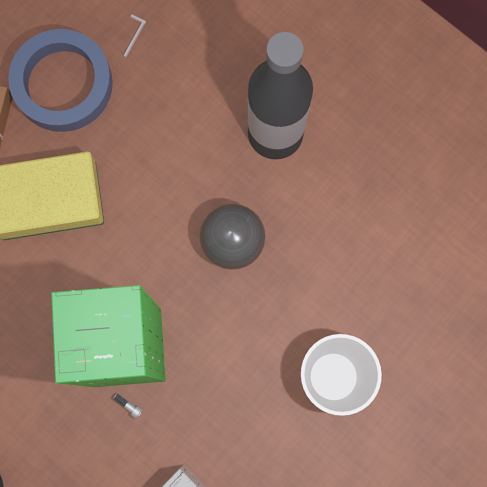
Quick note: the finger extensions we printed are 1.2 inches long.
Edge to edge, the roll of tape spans 4.2 inches.
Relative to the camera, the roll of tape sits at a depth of 38.1 inches.
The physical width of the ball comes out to 2.5 inches.
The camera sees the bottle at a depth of 31.6 inches.
